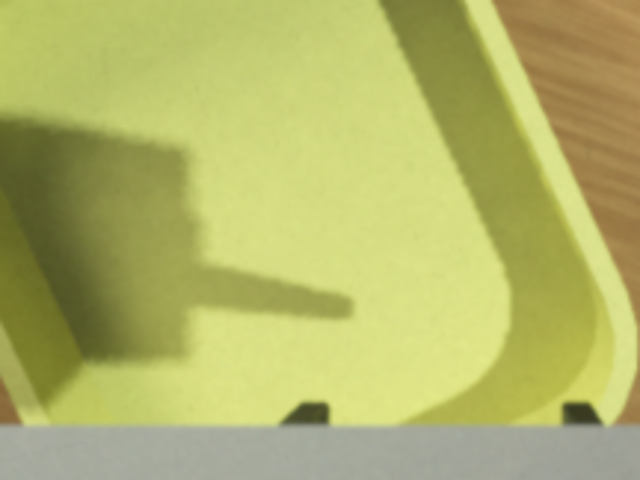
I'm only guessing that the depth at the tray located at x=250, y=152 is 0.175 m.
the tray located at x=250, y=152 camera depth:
0.23 m
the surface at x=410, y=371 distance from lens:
0.231 m
